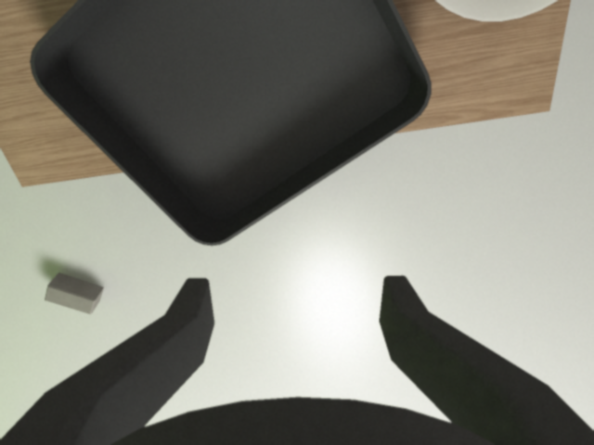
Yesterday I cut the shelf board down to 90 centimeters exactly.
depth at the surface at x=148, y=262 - 43.2 centimeters
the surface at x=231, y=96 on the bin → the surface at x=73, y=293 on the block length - 28.6 centimeters
